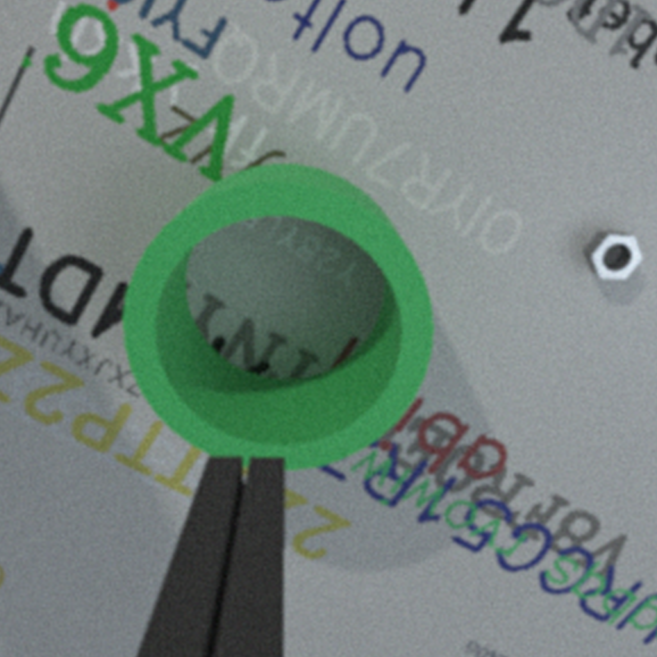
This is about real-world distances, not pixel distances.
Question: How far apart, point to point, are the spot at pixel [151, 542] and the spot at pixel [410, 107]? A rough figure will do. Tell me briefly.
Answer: roughly 21 cm

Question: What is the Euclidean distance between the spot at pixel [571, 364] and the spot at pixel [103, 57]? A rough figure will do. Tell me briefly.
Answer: approx 21 cm

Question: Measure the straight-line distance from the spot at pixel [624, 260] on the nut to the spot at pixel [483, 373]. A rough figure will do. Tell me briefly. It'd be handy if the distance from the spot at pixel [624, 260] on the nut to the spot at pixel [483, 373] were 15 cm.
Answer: ~7 cm

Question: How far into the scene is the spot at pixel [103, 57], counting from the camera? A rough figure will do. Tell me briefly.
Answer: Looks like 20 cm.

